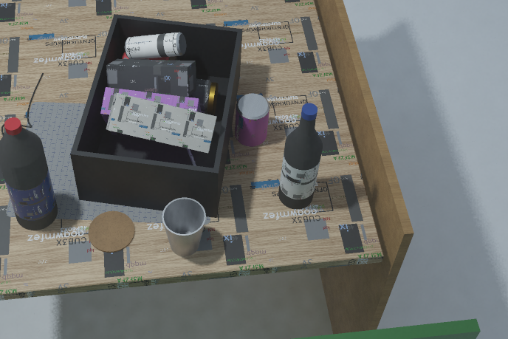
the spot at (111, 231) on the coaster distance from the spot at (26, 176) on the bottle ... 24 cm
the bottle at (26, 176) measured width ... 8 cm
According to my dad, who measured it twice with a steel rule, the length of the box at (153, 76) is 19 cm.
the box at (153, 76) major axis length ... 19 cm
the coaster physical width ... 9 cm
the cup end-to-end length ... 12 cm
